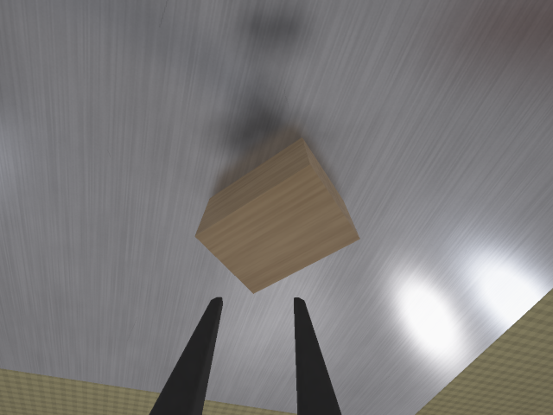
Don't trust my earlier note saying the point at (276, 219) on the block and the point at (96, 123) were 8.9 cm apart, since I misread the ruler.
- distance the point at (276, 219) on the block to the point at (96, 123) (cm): 9.9
